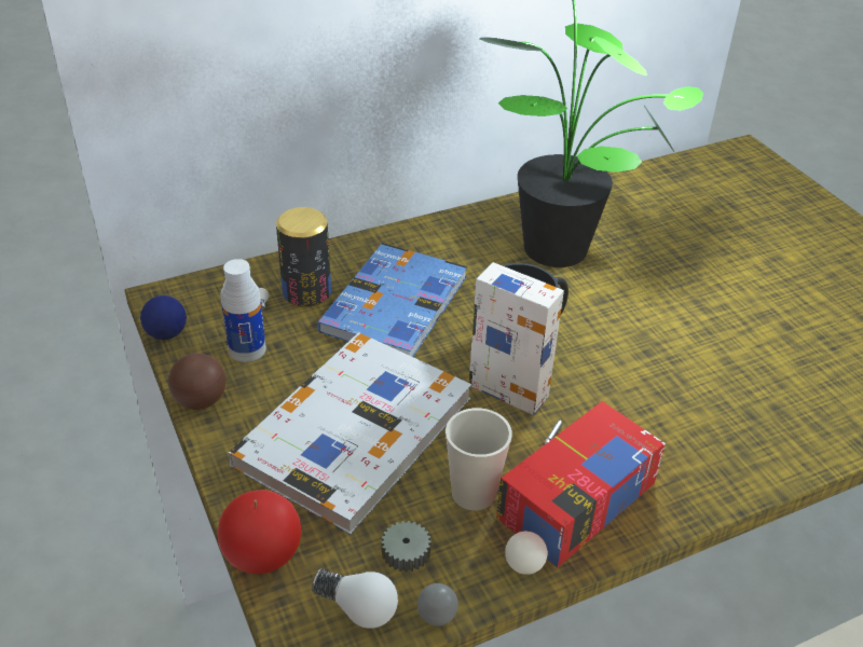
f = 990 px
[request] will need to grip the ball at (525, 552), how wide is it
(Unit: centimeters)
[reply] 4.1 cm
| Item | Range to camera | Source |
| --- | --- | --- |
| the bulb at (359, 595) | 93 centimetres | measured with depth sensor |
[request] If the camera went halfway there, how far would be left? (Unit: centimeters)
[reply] 46.5 cm
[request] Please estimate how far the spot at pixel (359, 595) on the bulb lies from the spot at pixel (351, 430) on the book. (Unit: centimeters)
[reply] 23.6 cm
